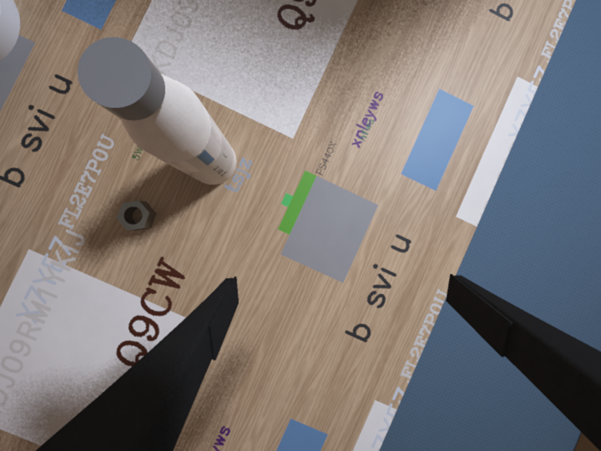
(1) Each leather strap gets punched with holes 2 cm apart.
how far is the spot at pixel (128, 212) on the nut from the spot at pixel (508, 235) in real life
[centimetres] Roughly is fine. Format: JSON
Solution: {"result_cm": 111}
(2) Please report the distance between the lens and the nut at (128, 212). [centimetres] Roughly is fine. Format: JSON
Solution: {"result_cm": 25}
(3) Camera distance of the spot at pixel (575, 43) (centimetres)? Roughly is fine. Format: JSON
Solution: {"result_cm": 93}
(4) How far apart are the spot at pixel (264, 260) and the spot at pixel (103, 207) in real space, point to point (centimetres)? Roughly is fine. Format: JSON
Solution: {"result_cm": 16}
